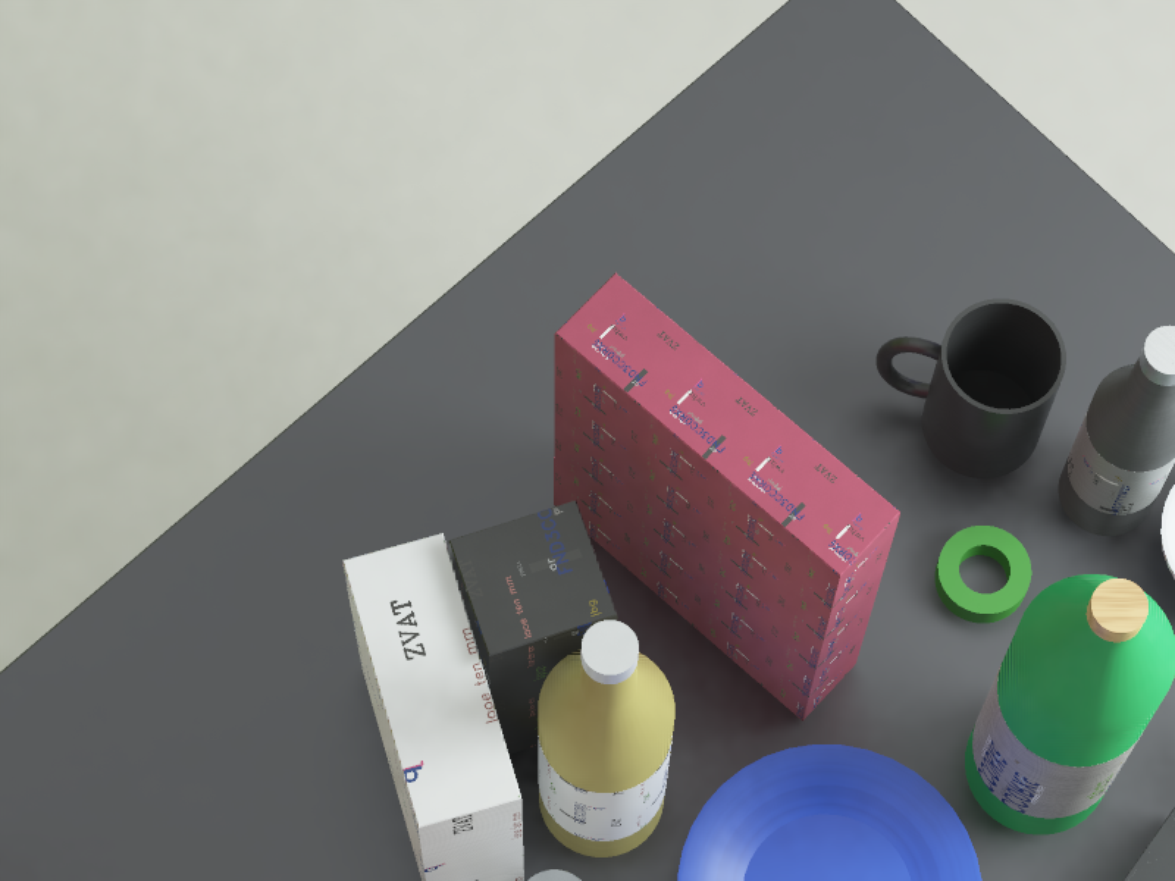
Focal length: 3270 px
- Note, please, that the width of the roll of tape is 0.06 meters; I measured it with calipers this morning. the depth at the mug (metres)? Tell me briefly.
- Depth: 2.21 meters.
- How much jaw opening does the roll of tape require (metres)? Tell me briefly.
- 0.06 meters wide.
